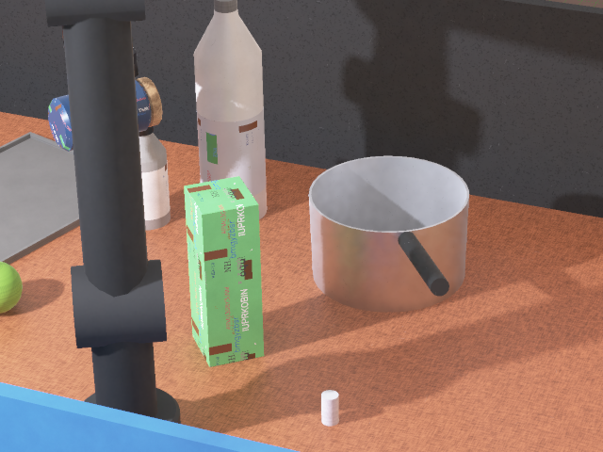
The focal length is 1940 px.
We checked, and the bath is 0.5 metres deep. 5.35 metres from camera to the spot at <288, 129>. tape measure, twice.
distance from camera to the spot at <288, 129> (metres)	5.35
